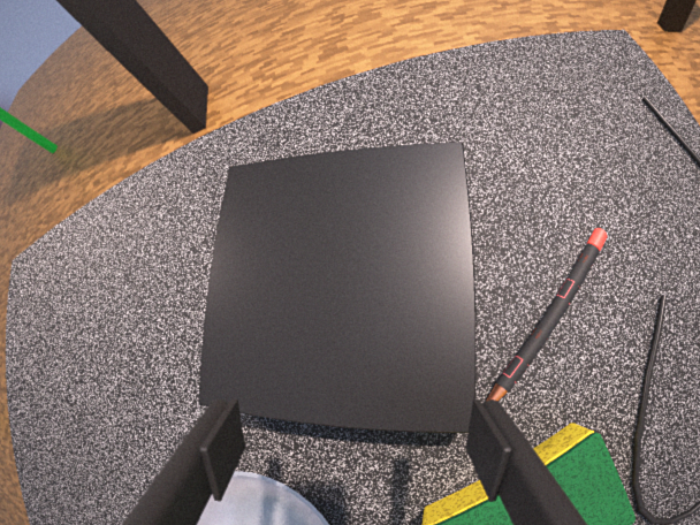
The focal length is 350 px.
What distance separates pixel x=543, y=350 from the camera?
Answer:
18.8 cm
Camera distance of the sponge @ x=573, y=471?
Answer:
13 cm
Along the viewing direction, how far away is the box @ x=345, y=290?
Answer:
18.9 cm
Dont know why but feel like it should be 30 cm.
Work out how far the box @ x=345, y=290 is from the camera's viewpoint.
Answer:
18.9 cm
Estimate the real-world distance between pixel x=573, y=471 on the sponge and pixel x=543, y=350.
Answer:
7.9 cm
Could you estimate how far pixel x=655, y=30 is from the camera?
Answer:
87.6 cm
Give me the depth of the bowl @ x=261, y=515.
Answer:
19.5 cm
